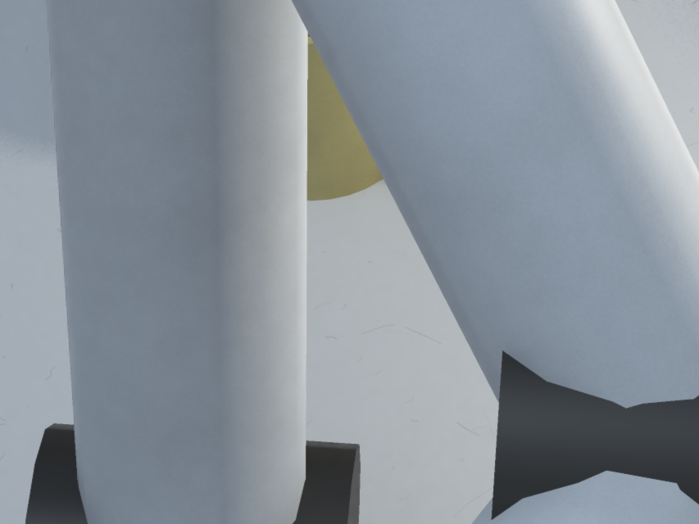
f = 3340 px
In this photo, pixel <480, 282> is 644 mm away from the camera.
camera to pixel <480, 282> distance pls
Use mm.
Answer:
644
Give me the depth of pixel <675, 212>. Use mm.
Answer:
643
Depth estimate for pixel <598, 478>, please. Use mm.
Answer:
640
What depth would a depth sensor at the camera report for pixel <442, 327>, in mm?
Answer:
991
